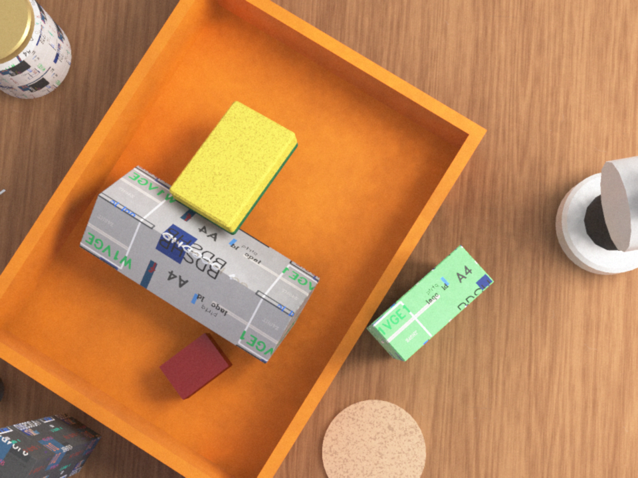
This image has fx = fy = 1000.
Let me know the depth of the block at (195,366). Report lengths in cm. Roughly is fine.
92 cm.
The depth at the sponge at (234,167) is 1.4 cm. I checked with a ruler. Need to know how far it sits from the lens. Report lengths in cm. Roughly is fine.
1.4 cm can't be right. It looks like about 90 cm.
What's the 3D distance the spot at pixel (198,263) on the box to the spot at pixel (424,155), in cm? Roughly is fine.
25 cm.
